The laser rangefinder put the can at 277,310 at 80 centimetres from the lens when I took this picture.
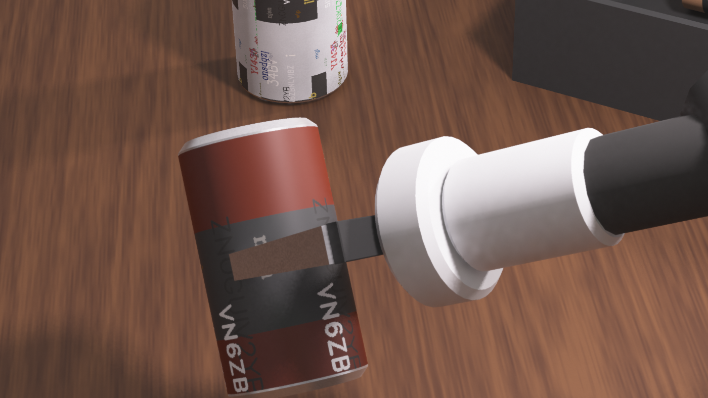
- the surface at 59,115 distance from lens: 118 centimetres
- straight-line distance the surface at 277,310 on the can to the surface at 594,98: 45 centimetres
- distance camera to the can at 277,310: 80 centimetres
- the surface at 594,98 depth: 118 centimetres
